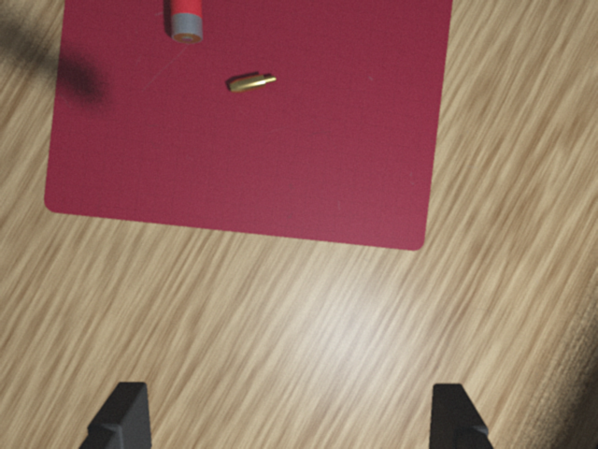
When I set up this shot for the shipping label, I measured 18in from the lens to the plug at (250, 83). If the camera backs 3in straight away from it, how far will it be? 21in
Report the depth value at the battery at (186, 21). 16.9in
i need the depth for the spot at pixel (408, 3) 19.6in
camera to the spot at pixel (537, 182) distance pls 21in
